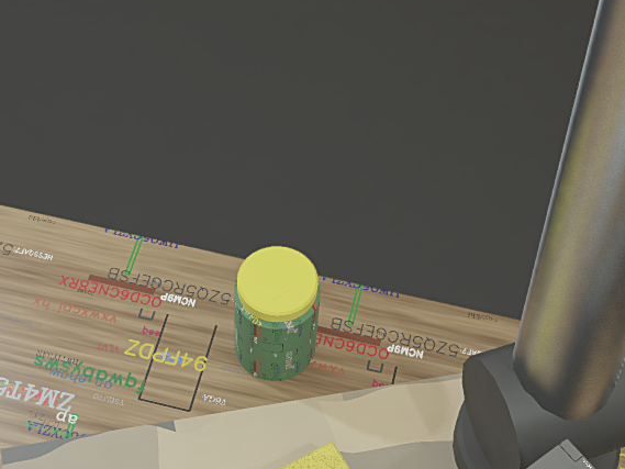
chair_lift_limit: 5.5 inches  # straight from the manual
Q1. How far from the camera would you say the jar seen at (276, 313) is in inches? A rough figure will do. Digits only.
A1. 43

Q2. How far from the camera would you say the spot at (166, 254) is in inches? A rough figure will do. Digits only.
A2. 50

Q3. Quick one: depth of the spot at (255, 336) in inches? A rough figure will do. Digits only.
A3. 44

